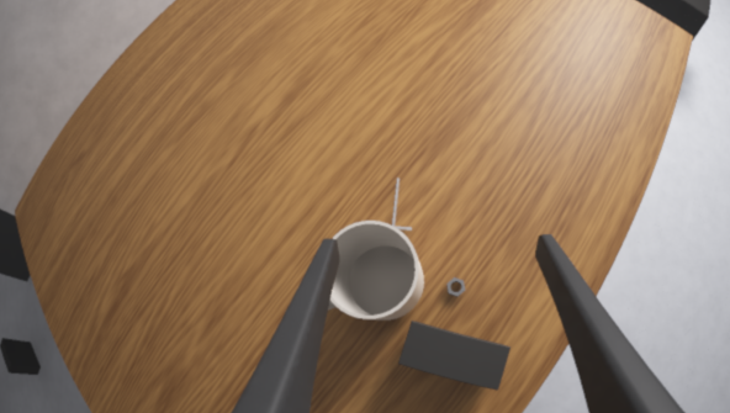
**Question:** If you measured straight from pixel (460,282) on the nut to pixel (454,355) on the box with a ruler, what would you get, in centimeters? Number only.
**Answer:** 9.4

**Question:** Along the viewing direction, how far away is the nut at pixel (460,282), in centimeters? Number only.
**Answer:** 39.3

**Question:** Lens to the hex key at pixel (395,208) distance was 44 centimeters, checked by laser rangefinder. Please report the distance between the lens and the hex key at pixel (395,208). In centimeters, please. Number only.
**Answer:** 44

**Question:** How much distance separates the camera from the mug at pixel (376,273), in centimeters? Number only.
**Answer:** 41.9

